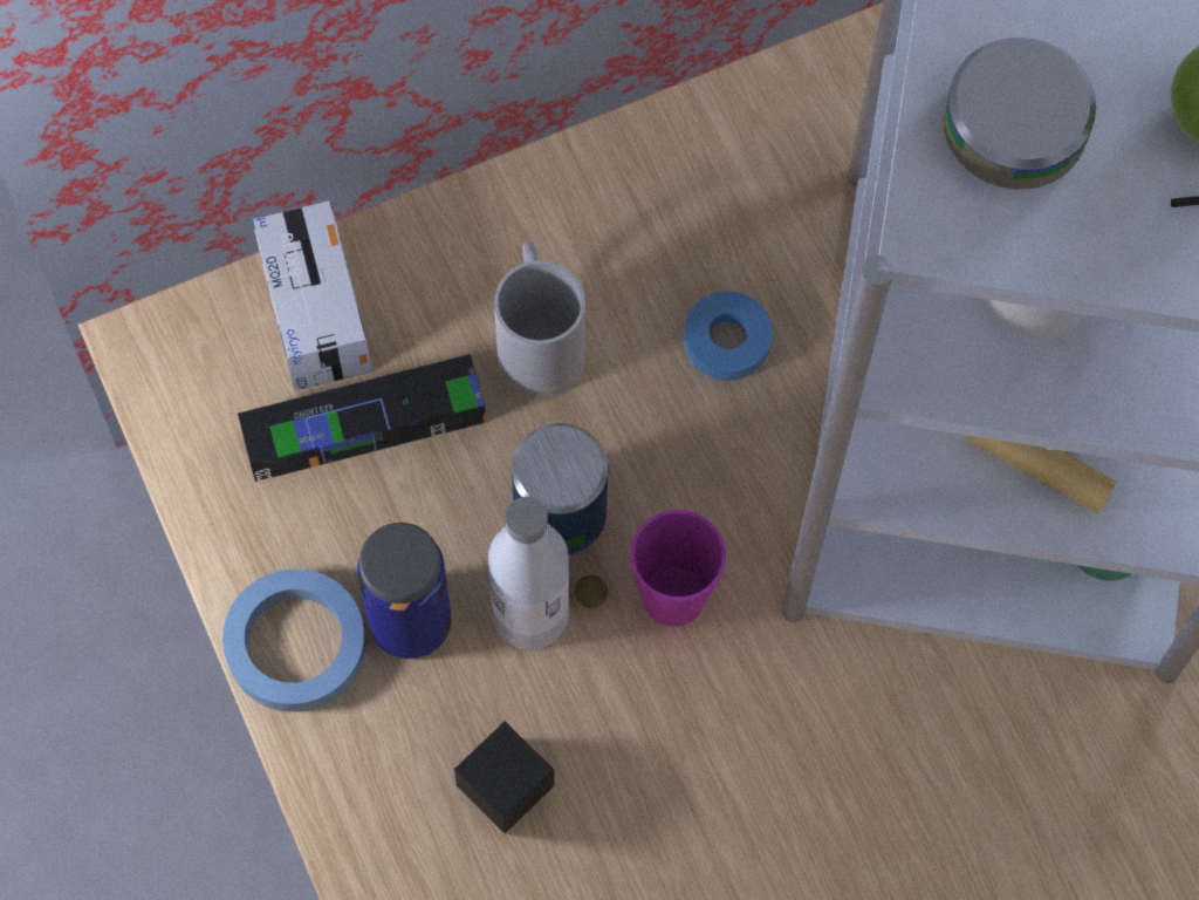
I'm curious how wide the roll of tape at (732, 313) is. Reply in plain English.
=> Approximately 0.07 metres.
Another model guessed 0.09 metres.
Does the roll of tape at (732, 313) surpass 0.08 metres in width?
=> nope
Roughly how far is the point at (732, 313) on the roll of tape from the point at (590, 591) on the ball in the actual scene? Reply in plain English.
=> The distance is about 0.27 metres.
